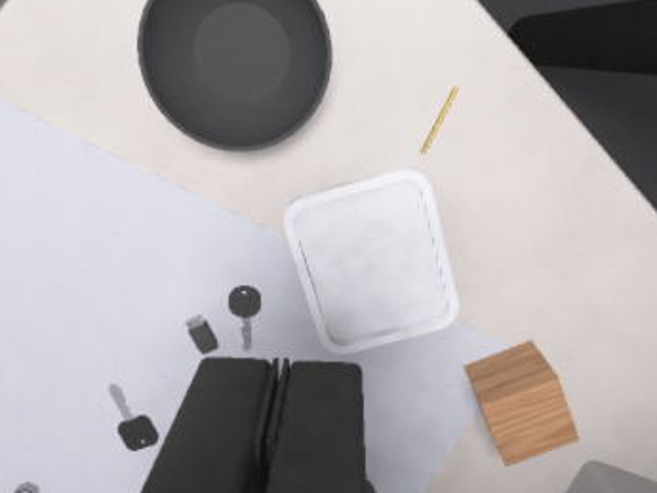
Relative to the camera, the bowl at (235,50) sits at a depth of 41 cm.
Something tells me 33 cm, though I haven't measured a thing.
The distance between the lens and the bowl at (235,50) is 41 cm.
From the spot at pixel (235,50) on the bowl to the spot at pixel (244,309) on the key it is 18 cm.
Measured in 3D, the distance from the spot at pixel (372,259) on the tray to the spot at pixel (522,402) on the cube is 15 cm.
